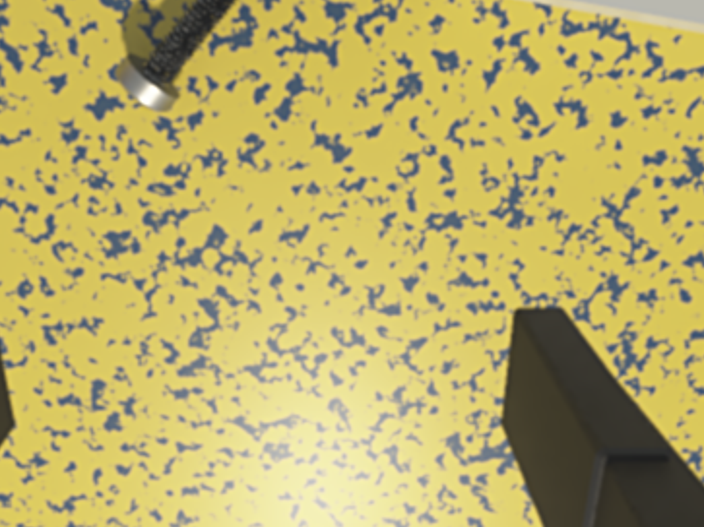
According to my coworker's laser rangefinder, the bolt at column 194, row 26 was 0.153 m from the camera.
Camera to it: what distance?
0.153 m
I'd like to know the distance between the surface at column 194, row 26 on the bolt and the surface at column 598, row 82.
about 0.107 m
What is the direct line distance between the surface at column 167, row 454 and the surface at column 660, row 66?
about 0.189 m
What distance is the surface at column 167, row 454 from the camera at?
about 0.217 m
